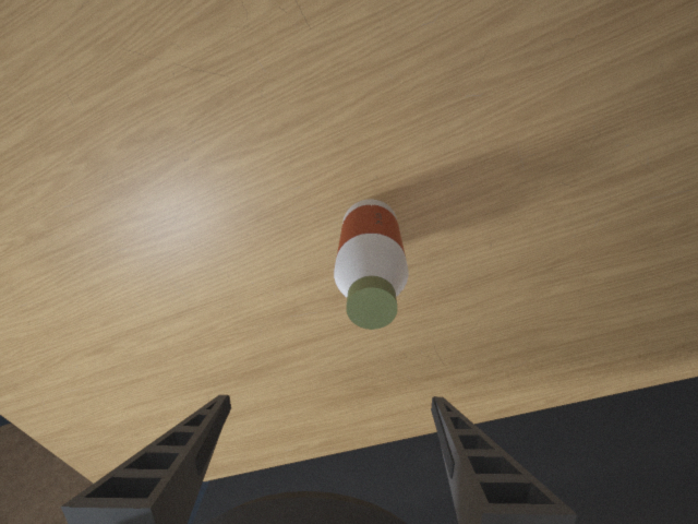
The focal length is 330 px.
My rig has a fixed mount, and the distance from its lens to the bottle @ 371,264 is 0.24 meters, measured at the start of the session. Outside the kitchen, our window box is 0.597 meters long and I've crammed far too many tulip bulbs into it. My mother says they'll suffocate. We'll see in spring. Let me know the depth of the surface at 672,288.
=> 0.38 meters
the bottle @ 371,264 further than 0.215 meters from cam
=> yes
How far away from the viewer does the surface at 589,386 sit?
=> 0.46 meters
